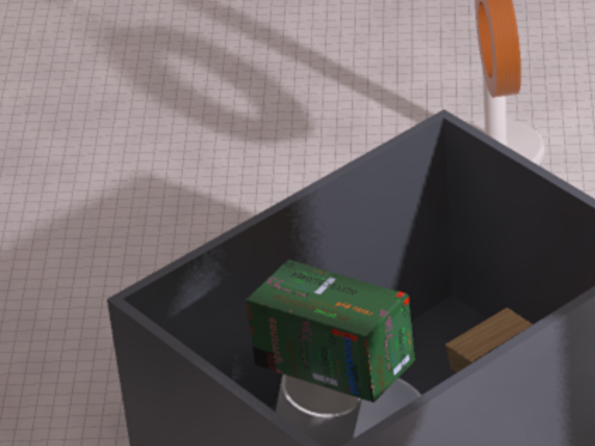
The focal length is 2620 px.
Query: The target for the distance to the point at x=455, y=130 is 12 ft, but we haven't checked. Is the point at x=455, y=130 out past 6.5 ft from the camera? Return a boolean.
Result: True
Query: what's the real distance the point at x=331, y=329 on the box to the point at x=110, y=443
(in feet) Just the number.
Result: 1.1
